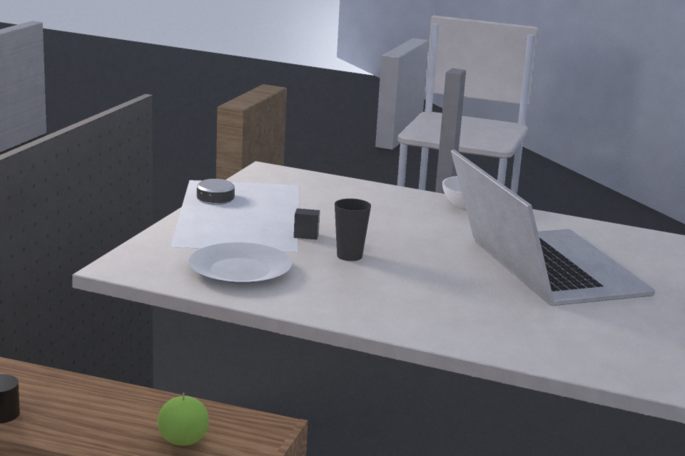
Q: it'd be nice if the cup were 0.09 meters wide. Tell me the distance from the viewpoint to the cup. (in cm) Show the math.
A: Real size ~ 6.1 cm
Endpoints: (335, 229), (366, 229)
Apparent size = 366 - 335 = 31 px
Focal length ~ 1190 px
Depth = focal length * real size / apparent size = 1190 * 6.1 / 31 = 234.2 cm
